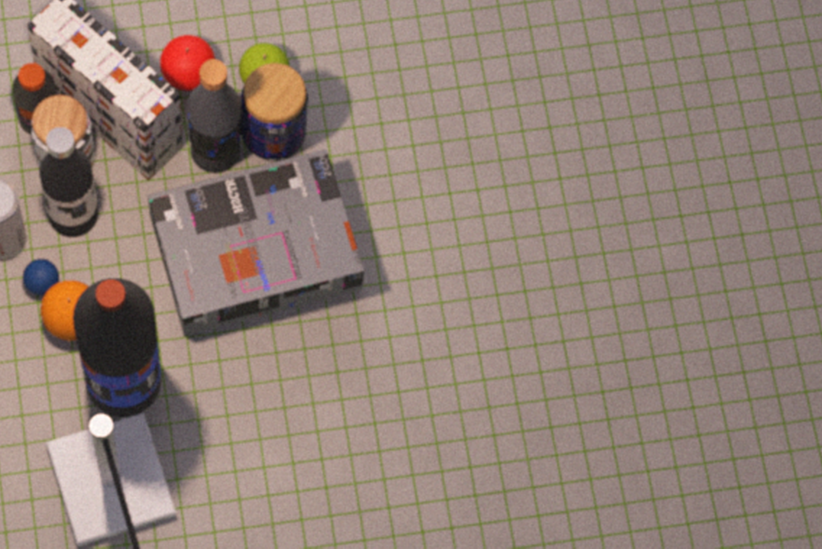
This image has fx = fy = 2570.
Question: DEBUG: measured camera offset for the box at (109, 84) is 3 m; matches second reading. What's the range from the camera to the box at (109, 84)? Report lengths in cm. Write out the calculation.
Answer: Distance ≈ 300.0 cm (your figure)
There's nothing to calculate: the depth is 300.0 cm.
